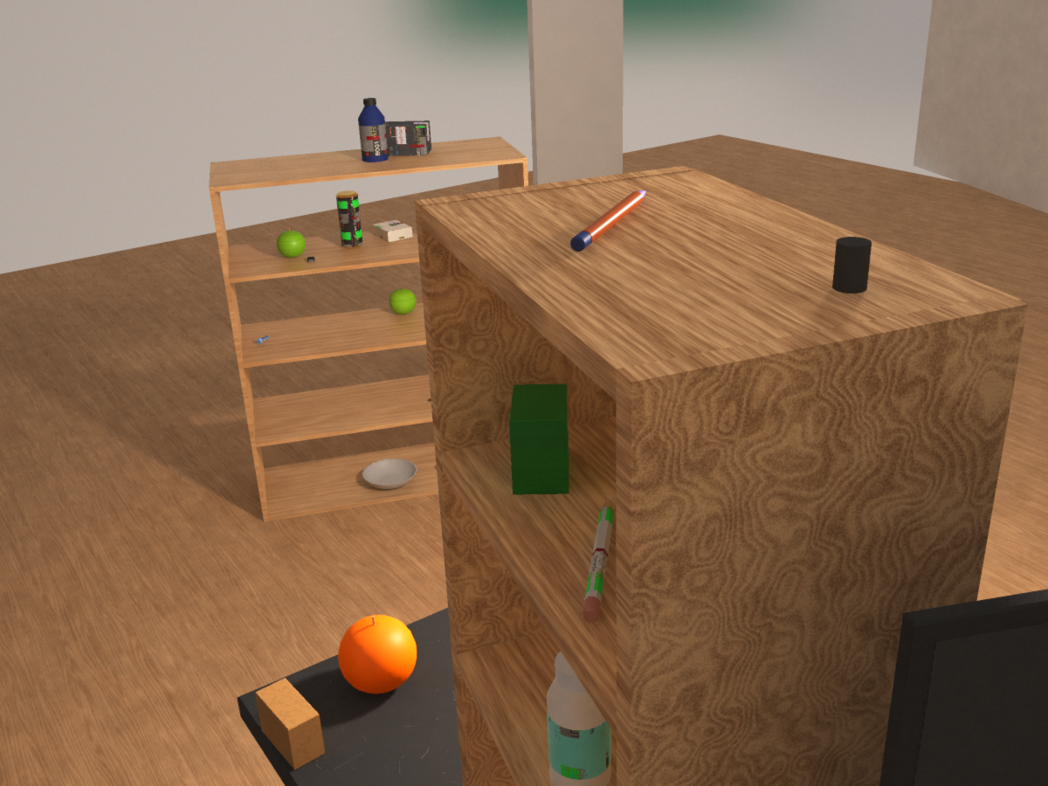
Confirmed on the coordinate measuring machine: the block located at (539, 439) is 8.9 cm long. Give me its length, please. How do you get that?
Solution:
True span = 8.9 cm (as stated)
So the length is 8.9 cm.
